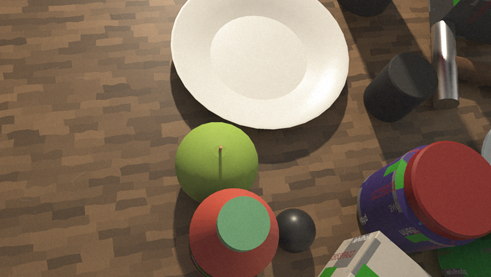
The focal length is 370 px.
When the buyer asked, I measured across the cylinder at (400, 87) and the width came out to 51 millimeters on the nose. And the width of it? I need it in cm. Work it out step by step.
Physical span ≈ 5.1 cm, as given
Answer: 5.1 cm
